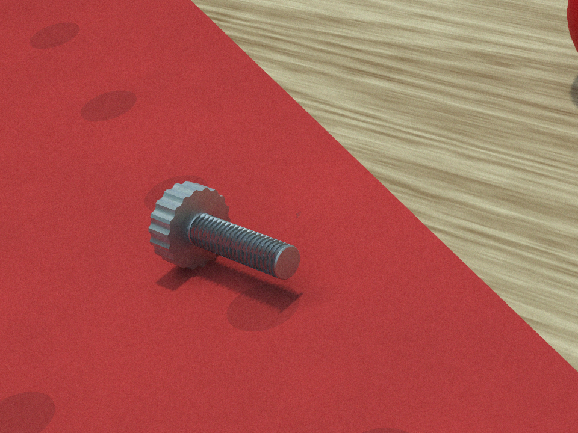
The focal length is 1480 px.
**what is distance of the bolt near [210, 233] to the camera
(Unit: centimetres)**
33 cm

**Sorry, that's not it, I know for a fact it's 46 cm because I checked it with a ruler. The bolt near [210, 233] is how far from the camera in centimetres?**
46 cm

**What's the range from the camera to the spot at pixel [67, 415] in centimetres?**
43 cm

